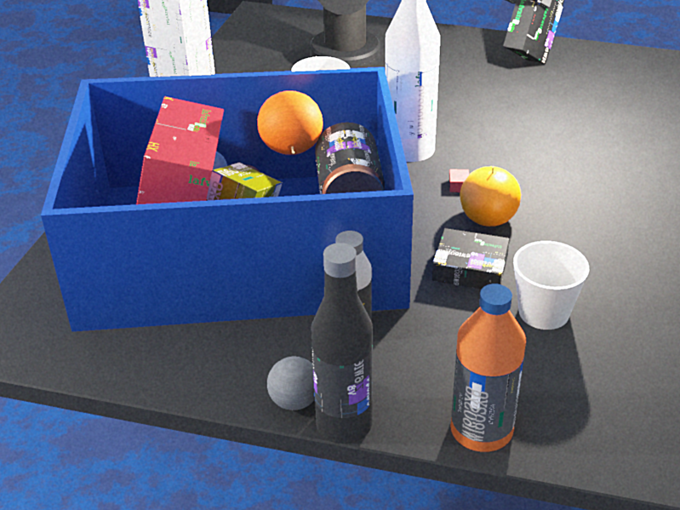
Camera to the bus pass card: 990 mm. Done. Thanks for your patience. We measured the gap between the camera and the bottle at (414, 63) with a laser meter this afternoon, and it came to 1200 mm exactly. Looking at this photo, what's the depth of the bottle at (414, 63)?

1200 mm

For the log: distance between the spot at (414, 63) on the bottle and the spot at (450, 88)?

267 mm

